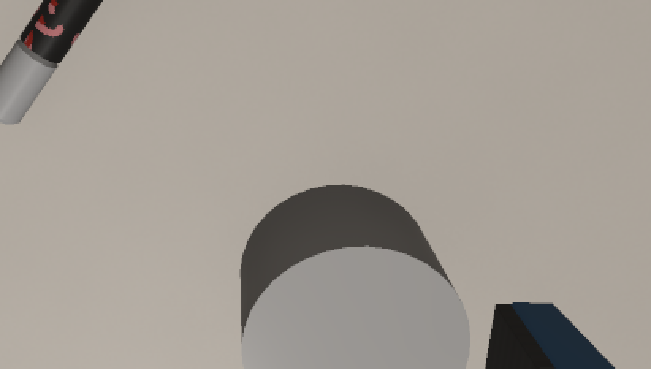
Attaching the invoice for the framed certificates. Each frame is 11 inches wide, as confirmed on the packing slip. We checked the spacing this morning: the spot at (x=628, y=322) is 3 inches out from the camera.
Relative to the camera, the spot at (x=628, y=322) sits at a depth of 3 inches.
